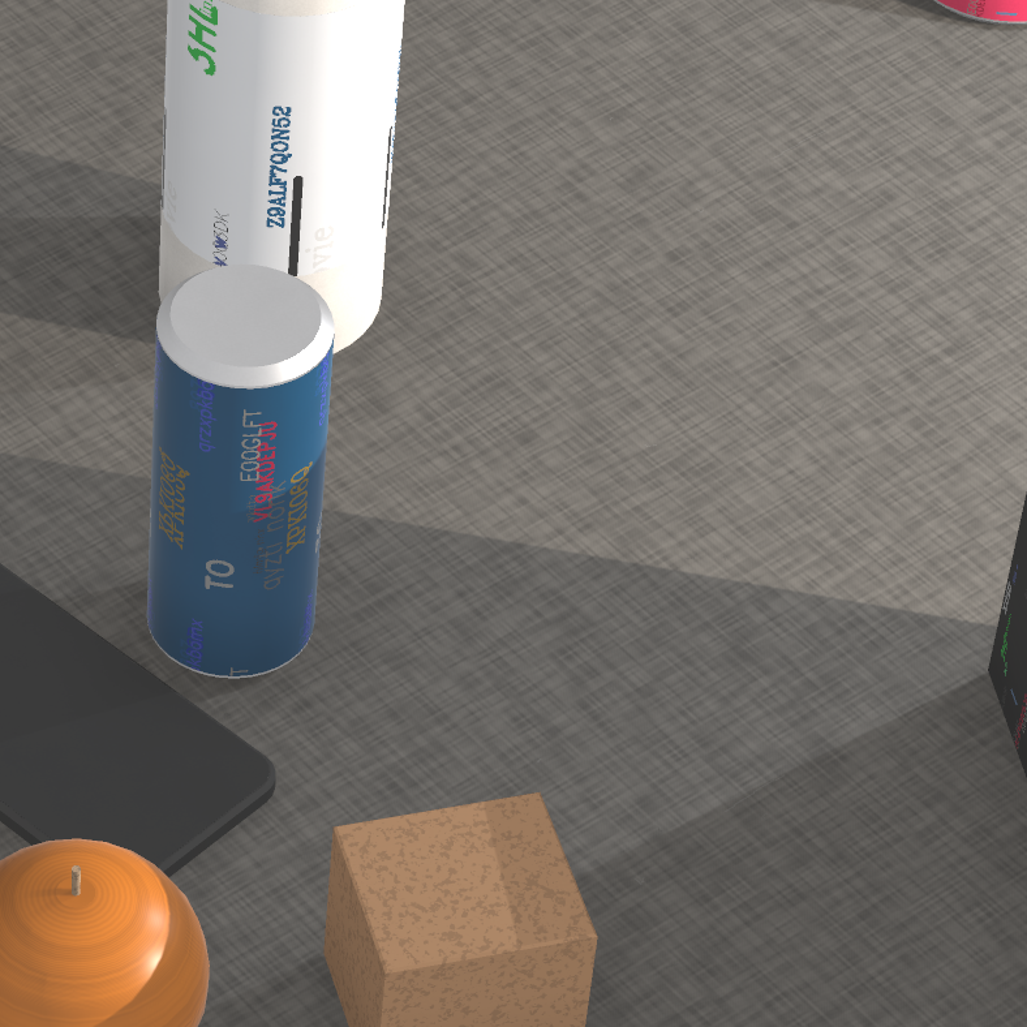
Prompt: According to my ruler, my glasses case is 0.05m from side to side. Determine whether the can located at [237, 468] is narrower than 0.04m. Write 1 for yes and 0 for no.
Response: 0

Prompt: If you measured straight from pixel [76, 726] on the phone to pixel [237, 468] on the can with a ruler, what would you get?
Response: Roughly 0.1m

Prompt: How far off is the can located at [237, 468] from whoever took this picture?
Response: Roughly 1.42m

